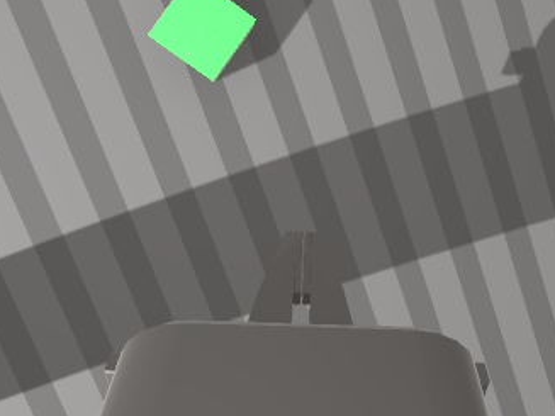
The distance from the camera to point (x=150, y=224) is 35 cm.
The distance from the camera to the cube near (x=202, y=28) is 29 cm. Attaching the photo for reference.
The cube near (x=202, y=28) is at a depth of 29 cm.
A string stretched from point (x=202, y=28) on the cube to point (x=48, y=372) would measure 24 cm.
